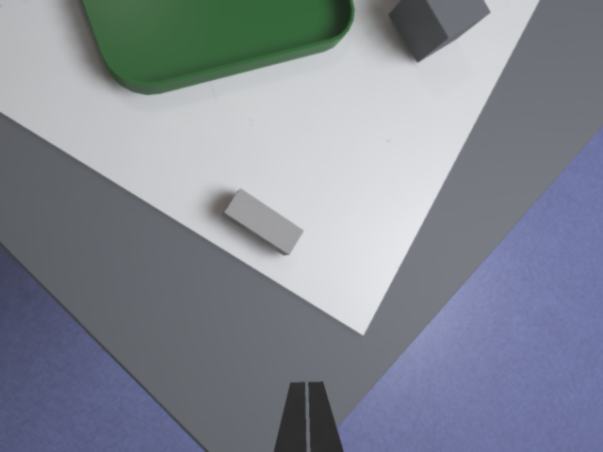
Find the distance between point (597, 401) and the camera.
The range from the camera to point (597, 401) is 121 centimeters.
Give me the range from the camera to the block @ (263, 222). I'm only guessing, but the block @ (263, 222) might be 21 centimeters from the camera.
The range from the camera to the block @ (263, 222) is 35 centimeters.
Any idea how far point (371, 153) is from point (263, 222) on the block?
Between point (263, 222) on the block and point (371, 153), the distance is 11 centimeters.
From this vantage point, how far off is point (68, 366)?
The z-distance from the camera to point (68, 366) is 89 centimeters.
